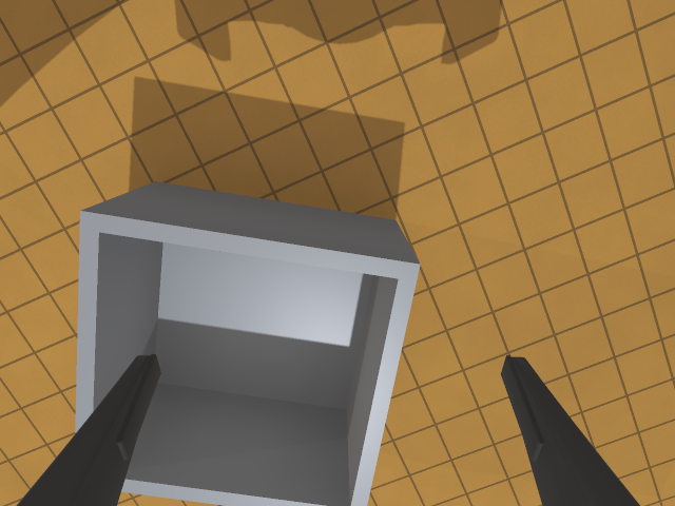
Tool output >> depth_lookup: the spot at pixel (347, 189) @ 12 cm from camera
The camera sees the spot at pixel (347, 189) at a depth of 12 cm.
